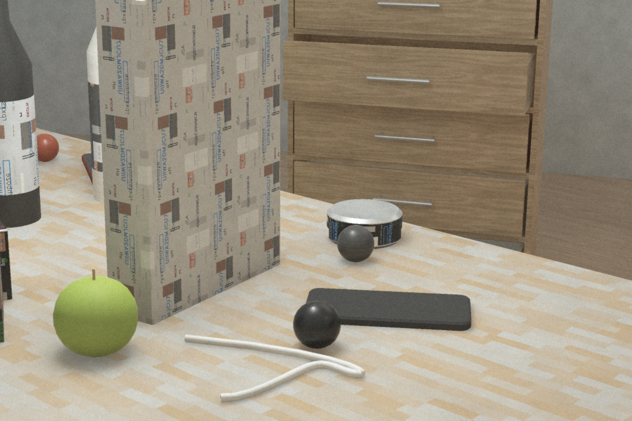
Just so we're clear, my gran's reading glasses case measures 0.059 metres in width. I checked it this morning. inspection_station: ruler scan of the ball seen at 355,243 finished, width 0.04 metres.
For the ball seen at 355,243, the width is 0.04 metres.
